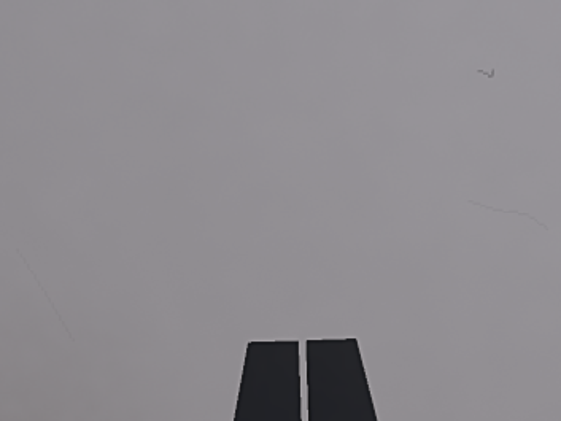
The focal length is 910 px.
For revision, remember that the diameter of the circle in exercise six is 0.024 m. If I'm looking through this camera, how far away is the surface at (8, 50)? 0.2 m
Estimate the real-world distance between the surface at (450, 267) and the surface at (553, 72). 0.06 m
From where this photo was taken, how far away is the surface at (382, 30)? 0.2 m
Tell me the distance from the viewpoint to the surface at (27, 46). 0.2 m
